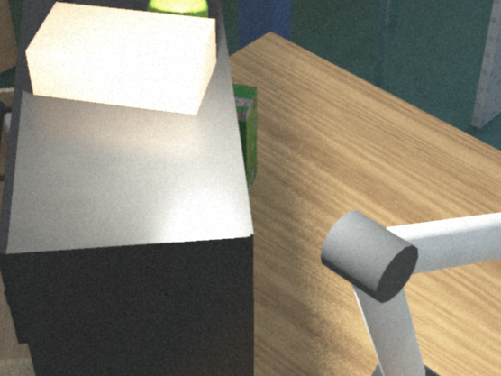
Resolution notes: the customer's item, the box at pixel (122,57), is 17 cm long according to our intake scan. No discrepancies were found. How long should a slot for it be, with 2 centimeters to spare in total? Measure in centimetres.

19 centimeters

